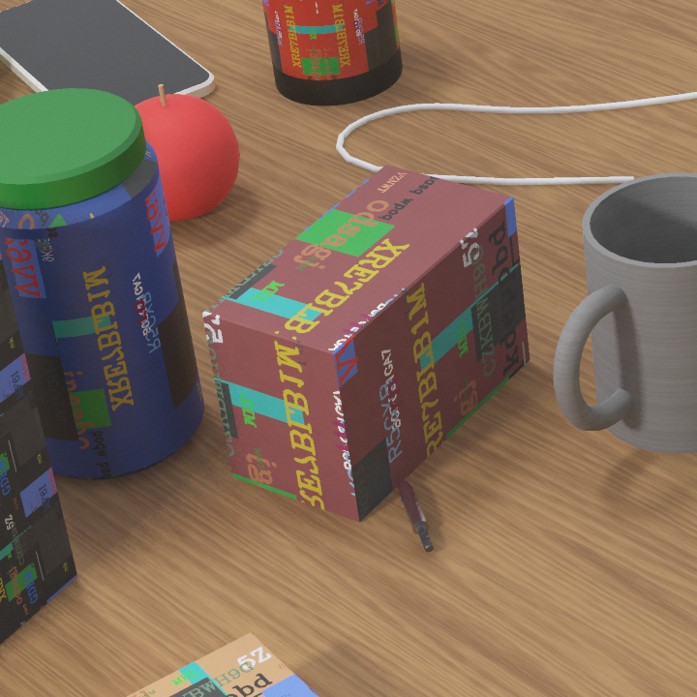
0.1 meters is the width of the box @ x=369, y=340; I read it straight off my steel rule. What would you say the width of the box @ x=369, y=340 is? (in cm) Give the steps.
Real size = 10.0 cm (as stated)
Answer: 10.0 cm
